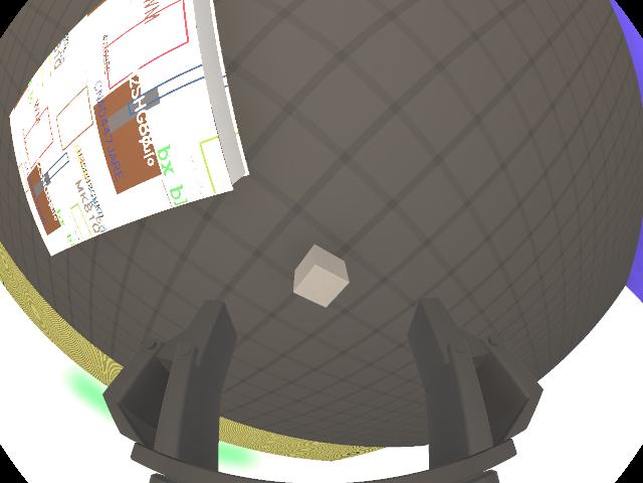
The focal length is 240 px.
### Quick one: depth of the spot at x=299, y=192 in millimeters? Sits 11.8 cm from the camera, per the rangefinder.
118 mm

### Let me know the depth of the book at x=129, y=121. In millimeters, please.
68 mm

